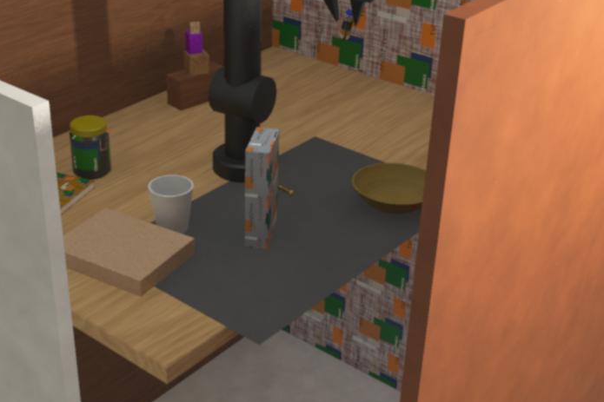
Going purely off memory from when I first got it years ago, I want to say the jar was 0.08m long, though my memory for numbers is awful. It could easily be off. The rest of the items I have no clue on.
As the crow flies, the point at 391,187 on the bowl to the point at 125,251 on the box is 0.51m.
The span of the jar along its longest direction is 0.11m.
